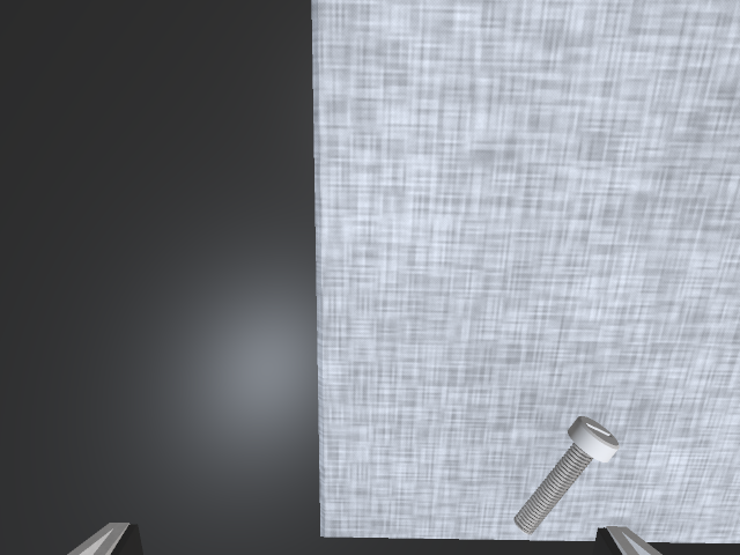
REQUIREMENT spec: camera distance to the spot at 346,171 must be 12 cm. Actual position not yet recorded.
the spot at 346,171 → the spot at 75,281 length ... 105 cm
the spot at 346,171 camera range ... 14 cm
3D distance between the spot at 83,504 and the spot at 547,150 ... 145 cm
